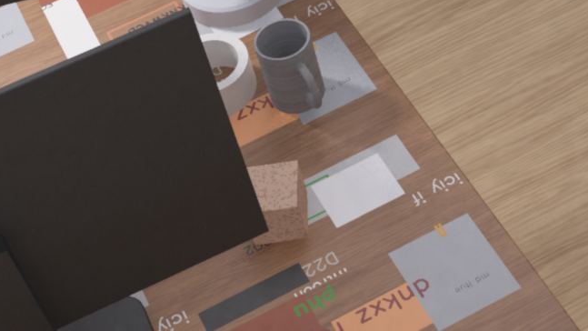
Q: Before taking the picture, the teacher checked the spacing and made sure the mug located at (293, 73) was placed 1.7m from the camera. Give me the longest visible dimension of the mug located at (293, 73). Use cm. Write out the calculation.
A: Distance from the camera = 170.0 cm (as stated)
Opposite edges: (276, 20), (302, 112)
Apparent size = sqrt((302 - 276)**2 + (112 - 20)**2) = 96 px
Focal length ~ 1460 px
Physical size = distance from the camera * apparent size / focal length = 170.0 * 96 / 1460 = 11.2 cm
